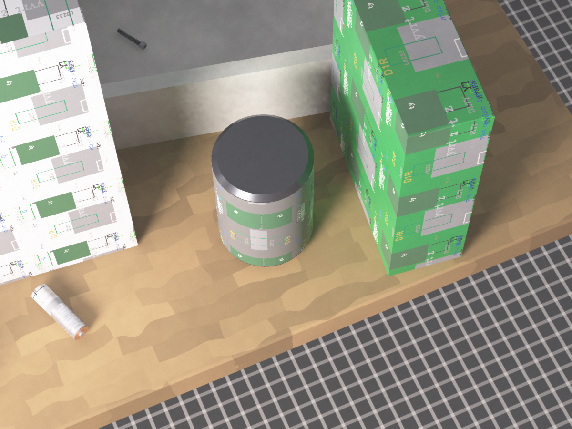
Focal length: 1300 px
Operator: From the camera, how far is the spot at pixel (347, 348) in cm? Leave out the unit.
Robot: 200.3
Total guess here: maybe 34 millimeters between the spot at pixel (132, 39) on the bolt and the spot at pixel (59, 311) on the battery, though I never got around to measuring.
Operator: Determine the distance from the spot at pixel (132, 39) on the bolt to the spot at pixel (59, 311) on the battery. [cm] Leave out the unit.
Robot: 26
